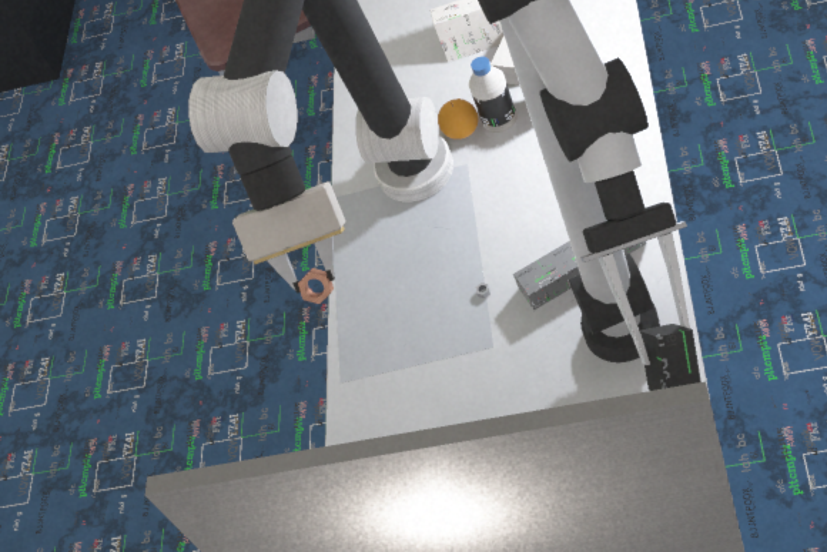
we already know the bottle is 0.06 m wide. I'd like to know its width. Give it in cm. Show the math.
Actual span ≈ 6.0 cm (given)
No estimate is needed, so the answer is 6.0 cm.
